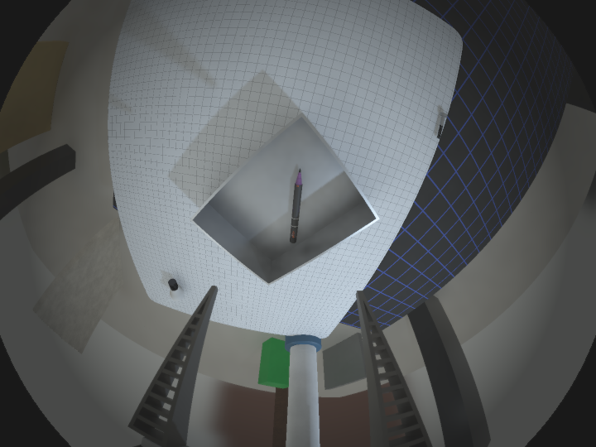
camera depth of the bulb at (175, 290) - 12 inches
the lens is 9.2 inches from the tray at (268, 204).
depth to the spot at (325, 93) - 6.7 inches
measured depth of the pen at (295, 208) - 8.9 inches
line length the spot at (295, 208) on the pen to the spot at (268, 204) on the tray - 1.3 inches
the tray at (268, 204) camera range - 9.2 inches
